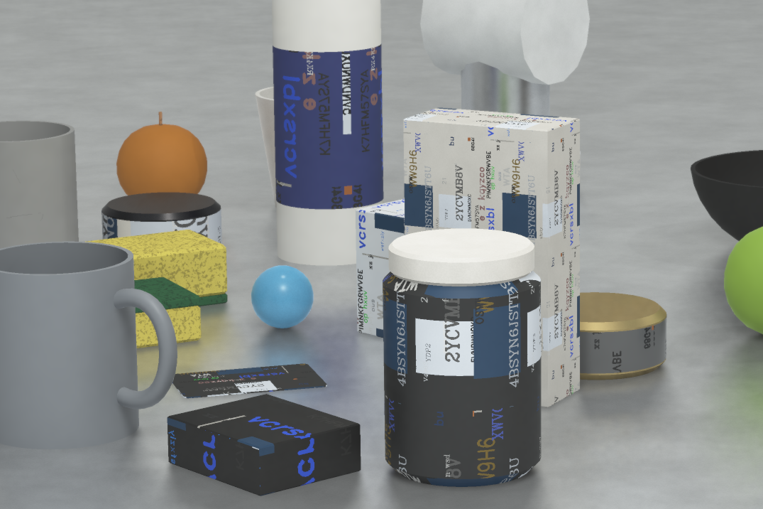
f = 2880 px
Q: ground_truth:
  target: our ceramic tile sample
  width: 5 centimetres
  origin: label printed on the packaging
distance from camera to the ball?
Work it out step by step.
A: Physical size ~ 3.9 cm
Opposite edges: (251, 296), (313, 296)
Size in pixels = 313 - 251 = 62 px
Depth = focal length * physical size / size in pixels = 2880 * 3.9 / 62 = 181.2 cm
